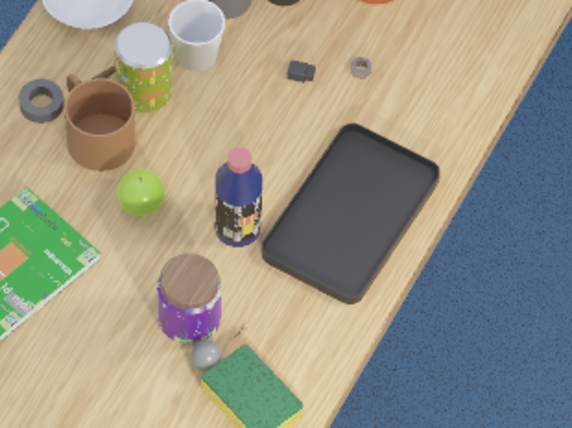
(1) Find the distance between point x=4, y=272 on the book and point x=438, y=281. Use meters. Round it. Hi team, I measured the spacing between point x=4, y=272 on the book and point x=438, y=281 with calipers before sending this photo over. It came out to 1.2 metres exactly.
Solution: 1.2 metres.
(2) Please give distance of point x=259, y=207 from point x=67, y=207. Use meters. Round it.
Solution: 0.3 metres.
